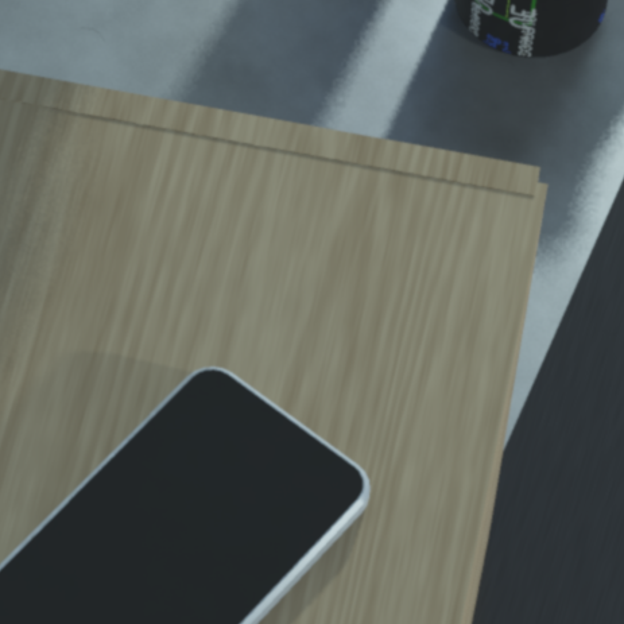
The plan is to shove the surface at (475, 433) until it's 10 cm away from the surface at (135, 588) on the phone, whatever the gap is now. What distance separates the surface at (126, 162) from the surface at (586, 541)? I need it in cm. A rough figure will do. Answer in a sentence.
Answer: The vector from the surface at (126, 162) to the surface at (586, 541) has a length of 30 cm.
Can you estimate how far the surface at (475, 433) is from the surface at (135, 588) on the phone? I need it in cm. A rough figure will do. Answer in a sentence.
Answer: The vector from the surface at (135, 588) on the phone to the surface at (475, 433) has a length of 12 cm.
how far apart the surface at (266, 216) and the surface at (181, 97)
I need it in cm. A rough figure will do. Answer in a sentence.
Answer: As the crow flies, the surface at (266, 216) to the surface at (181, 97) is 33 cm.
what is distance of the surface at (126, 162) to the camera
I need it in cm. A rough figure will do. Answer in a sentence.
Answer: The camera sees the surface at (126, 162) at a depth of 104 cm.
